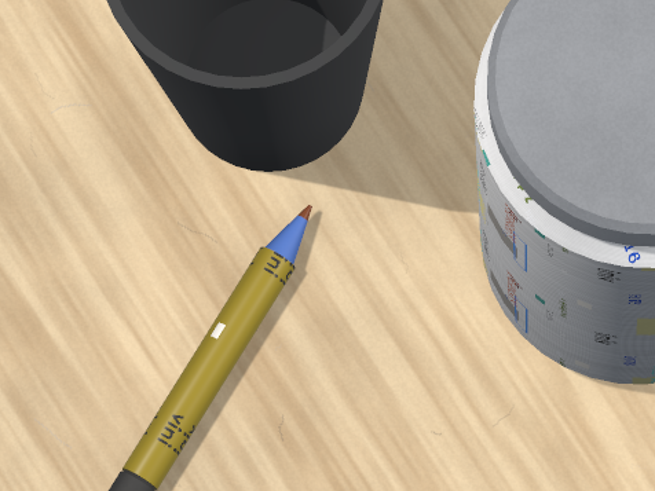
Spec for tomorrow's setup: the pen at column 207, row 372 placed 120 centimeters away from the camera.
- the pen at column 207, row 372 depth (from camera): 118 centimeters
